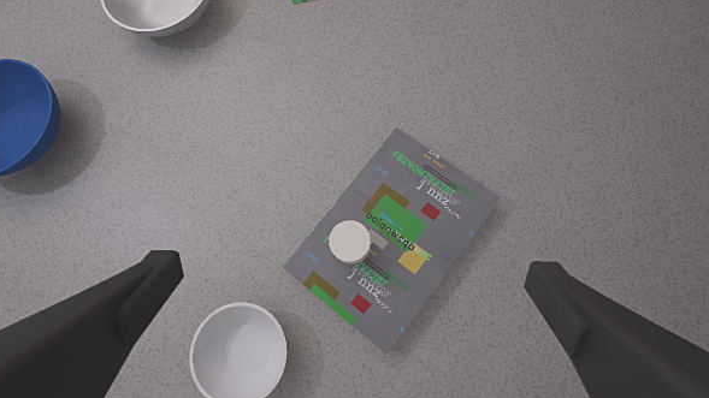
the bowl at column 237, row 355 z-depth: 33.4 cm
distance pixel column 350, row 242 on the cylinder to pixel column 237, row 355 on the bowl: 15.3 cm
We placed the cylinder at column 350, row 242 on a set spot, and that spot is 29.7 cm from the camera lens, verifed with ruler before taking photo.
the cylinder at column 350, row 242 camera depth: 29.7 cm
